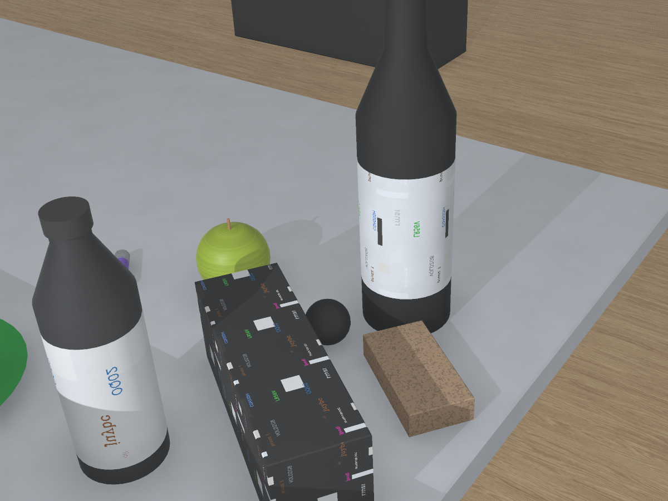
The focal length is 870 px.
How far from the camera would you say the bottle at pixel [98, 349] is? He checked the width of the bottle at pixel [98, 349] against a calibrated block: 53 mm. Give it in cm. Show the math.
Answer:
Real span ≈ 5.3 cm, as given
Edge pixels: (46, 352), (146, 327)
Span in the image = √((146 − 46)² + (352 − 327)²) = 103 px
Distance = focal length × real span / span in the image = 870 × 5.3 / 103 = 44.8 cm
